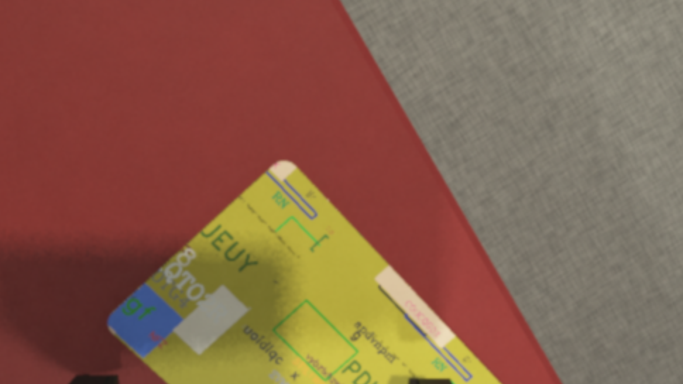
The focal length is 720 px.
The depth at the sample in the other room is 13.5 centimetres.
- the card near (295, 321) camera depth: 16.1 centimetres
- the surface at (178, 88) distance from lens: 14.6 centimetres
